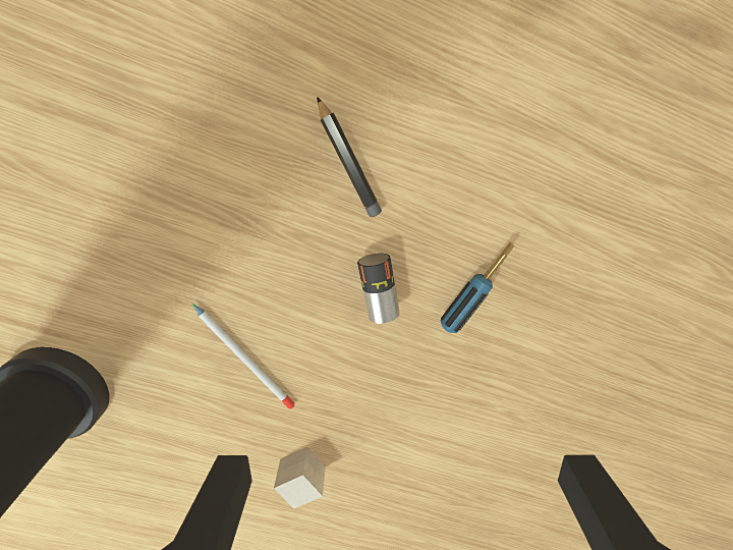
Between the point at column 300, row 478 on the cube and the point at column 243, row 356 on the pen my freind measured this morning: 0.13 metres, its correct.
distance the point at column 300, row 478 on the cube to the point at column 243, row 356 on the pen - 0.13 metres.
